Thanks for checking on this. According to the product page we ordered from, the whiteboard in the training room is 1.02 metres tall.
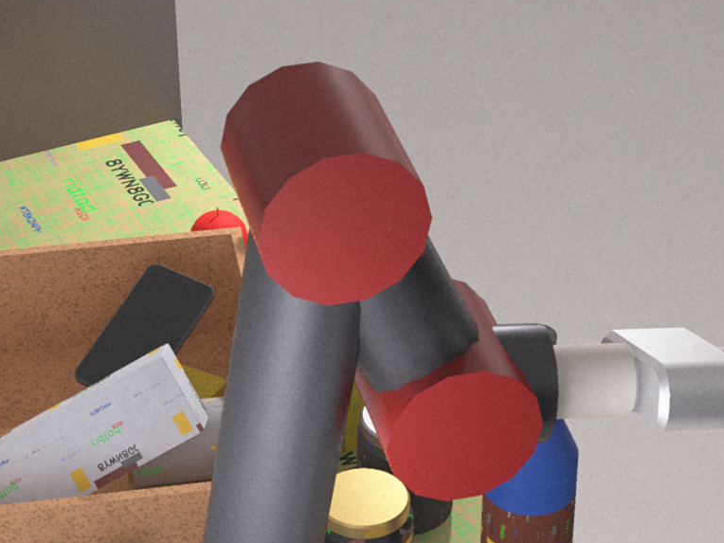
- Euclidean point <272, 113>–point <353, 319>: 0.14 metres
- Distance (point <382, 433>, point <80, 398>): 0.54 metres
